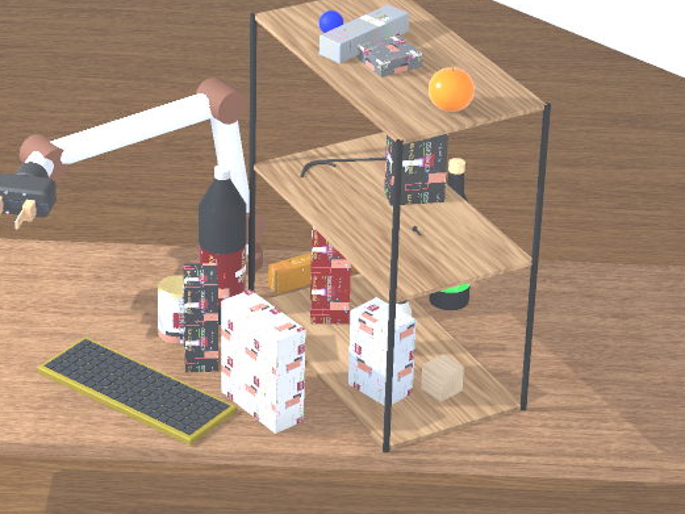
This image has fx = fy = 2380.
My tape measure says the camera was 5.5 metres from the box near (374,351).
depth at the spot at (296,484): 7.2 metres
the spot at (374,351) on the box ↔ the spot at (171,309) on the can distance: 0.5 metres
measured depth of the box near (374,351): 5.5 metres
